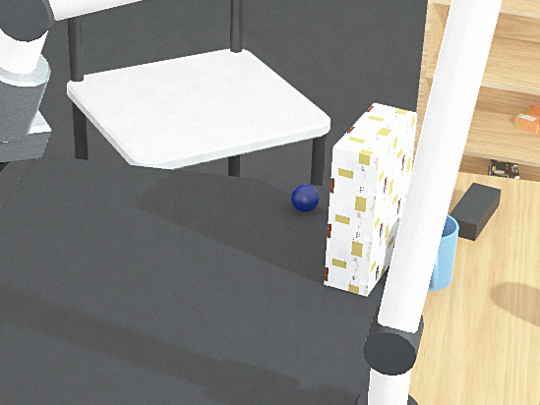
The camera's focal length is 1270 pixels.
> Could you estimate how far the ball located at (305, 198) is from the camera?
1.79 m
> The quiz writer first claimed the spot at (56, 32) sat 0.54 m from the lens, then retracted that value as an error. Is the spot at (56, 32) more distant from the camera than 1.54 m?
yes
